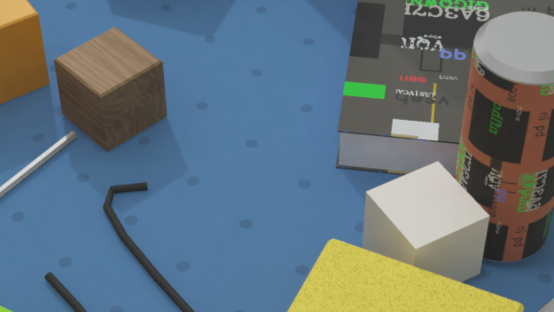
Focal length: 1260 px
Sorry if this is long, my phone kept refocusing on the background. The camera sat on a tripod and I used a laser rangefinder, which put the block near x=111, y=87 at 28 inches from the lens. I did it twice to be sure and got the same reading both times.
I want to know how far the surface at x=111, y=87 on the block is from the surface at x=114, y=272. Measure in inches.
4 inches
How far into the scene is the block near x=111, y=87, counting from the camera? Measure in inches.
28 inches
